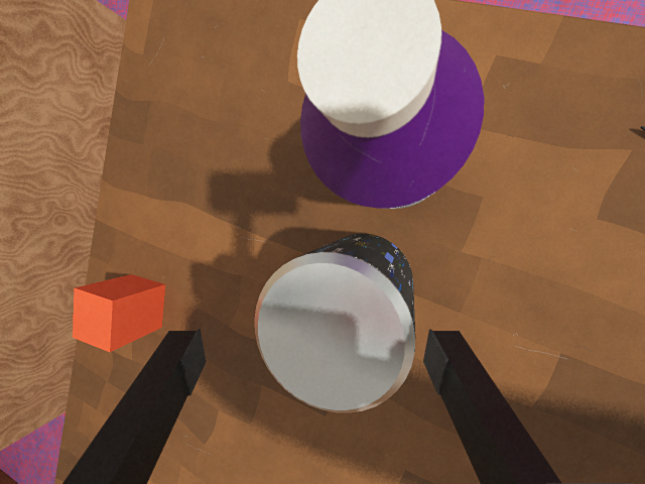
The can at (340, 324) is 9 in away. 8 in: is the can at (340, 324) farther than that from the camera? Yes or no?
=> Yes
